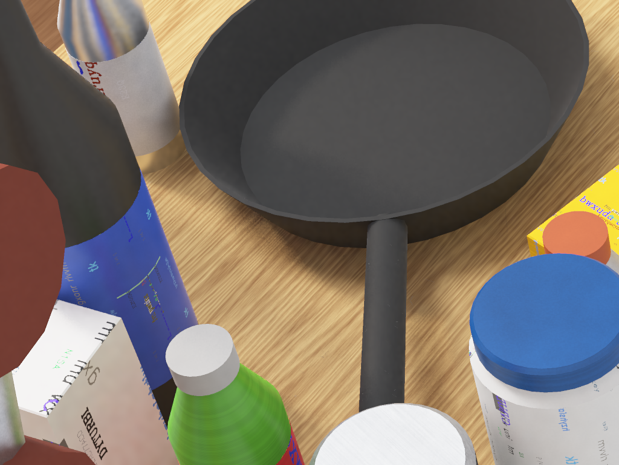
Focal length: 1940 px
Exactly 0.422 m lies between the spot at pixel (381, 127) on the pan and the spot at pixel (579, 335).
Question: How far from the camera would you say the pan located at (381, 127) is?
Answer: Approximately 1.336 m

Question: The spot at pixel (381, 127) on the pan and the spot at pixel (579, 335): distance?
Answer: 0.422 m

